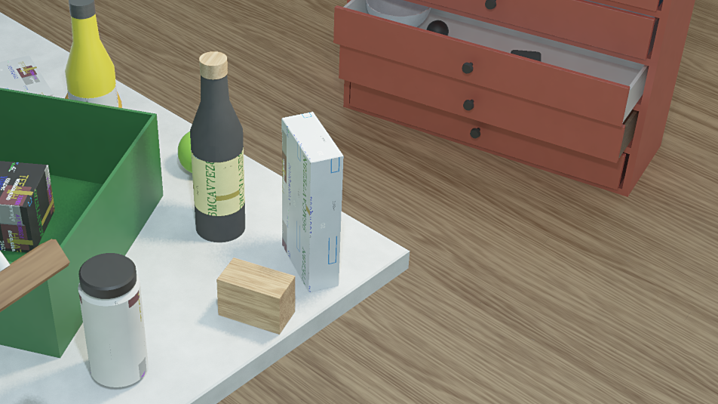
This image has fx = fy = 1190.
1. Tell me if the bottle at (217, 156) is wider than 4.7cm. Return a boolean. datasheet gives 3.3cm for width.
False
